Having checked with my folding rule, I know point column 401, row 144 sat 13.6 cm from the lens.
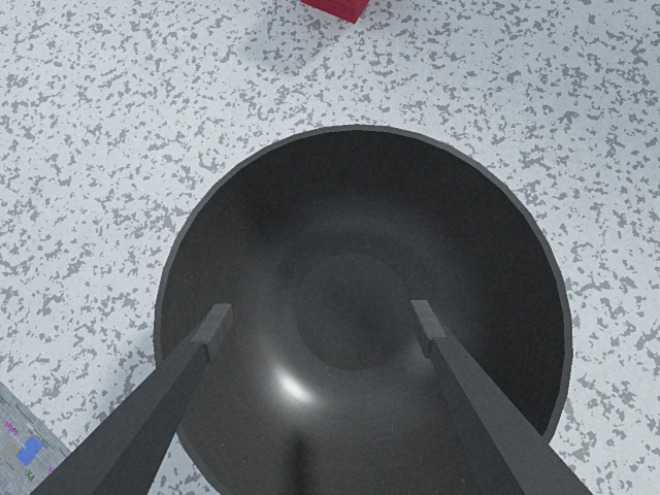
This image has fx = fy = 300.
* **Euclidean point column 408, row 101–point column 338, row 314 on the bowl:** 14.8 cm.
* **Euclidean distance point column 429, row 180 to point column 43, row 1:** 33.3 cm.
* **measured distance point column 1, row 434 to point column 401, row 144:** 145.1 cm.
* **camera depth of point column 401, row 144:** 13.6 cm.
